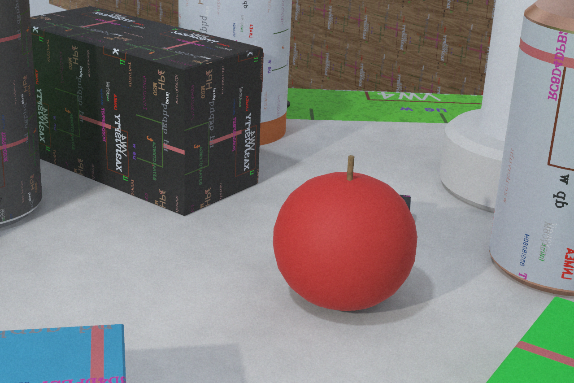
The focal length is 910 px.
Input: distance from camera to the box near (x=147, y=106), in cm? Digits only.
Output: 45.6
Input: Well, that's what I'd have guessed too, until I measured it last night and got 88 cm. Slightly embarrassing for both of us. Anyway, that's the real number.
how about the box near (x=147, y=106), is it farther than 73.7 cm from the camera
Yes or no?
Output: Yes
